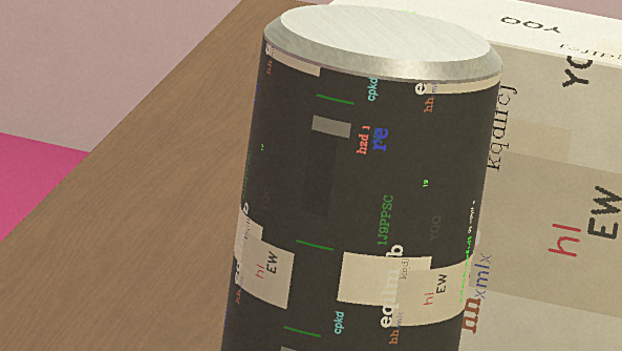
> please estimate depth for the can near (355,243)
93.5cm.
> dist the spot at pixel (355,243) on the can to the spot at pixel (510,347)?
16.5cm.
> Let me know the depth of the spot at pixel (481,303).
108.8cm.
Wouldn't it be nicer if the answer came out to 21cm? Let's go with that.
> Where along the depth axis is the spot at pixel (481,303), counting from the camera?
108.8cm.
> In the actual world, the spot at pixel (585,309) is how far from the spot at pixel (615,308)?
0.9cm.
